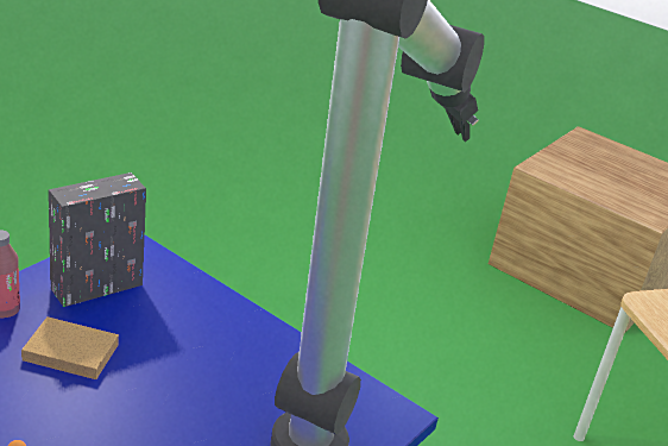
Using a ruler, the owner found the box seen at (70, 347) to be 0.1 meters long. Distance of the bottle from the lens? Depth: 1.2 meters.
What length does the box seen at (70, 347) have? Using the given value, 0.1 meters.
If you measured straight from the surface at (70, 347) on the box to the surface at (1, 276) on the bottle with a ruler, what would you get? It comes to 0.13 meters.
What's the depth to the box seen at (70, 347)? 1.17 meters from the camera.
